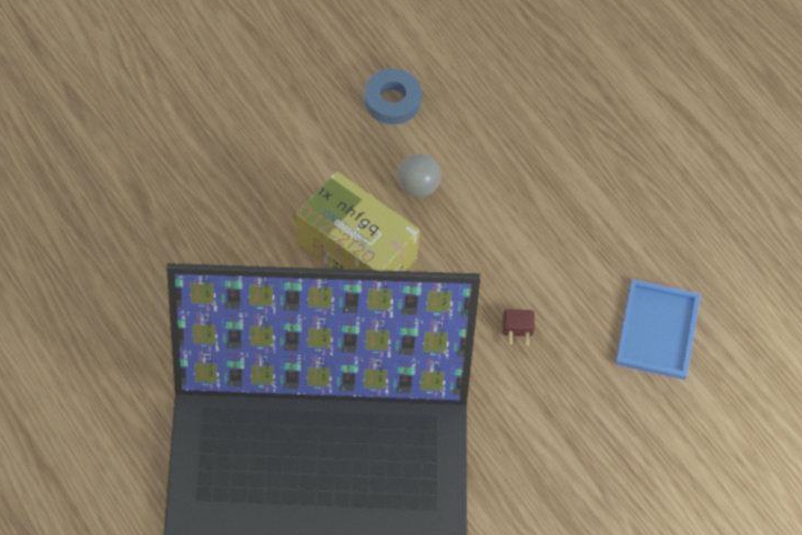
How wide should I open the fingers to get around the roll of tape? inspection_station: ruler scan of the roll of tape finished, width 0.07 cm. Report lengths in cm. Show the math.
0.07 cm can't be right, so I'll go by the picture.
Depth ≈ 220.4 cm
Edges: (365, 96), (420, 96)
Size in pixels = 420 − 365 = 55 px
Focal length ≈ 1790 px
True size = depth × size in pixels / focal length = 220.4 × 55 / 1790 = 6.8 cm
